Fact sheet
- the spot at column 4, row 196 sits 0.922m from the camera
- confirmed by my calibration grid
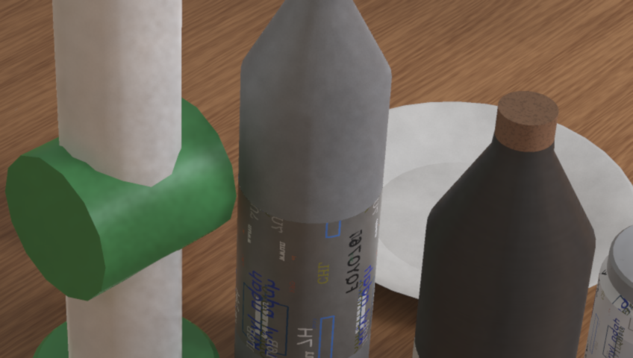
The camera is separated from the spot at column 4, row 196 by 0.922m.
